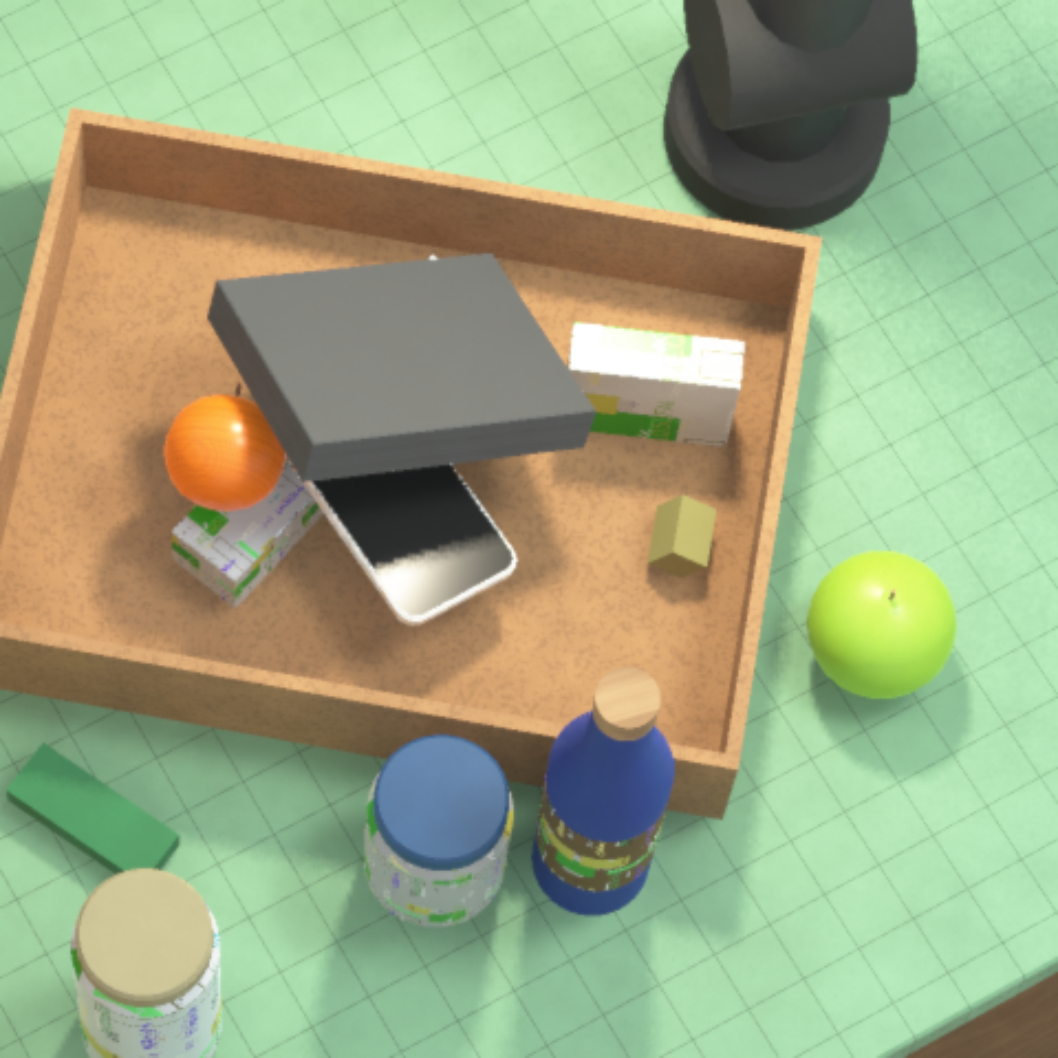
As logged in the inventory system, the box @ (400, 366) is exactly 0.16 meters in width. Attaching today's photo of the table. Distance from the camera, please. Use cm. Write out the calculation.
Actual span = 16.0 cm (your figure)
Endpoints: (244, 383), (551, 346)
Apparent span = sqrt((551 - 244)^2 + (383 - 346)^2) = 309 px
Focal length: about 4170 px
Distance from the camera = focal length * actual span / apparent span = 4170 * 16.0 / 309 = 215.9 cm
